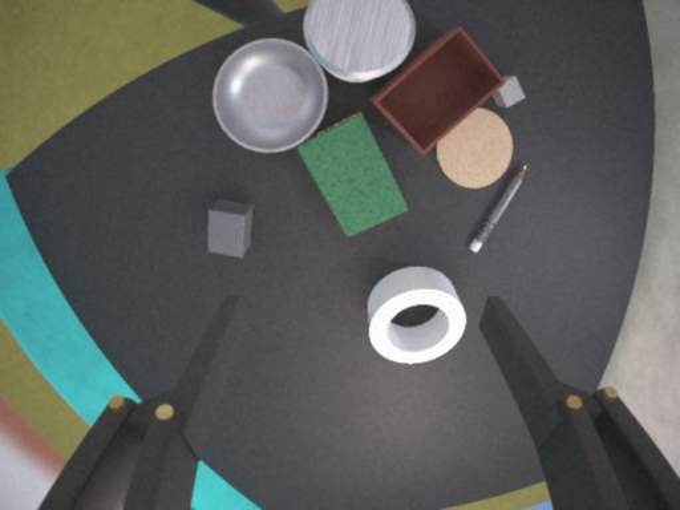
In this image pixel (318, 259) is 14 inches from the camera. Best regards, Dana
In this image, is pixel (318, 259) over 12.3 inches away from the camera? yep
